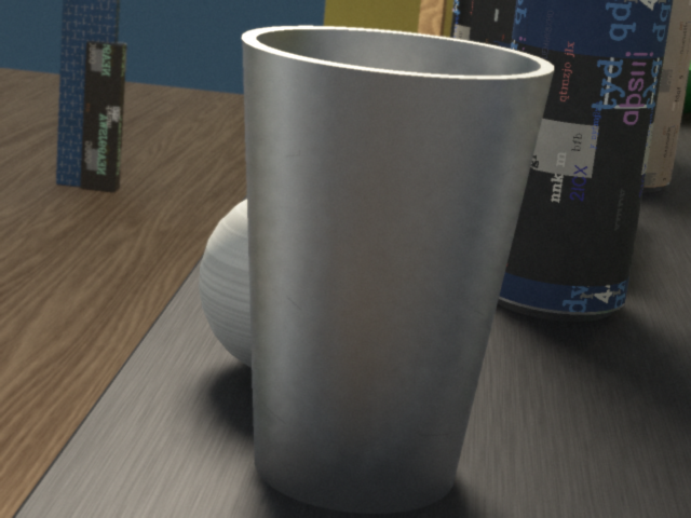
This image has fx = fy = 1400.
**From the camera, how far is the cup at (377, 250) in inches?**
12.2

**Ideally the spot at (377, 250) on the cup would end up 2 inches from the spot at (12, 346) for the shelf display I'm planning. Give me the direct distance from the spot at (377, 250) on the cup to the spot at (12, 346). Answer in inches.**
90.1

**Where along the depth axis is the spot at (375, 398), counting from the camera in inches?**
12.8

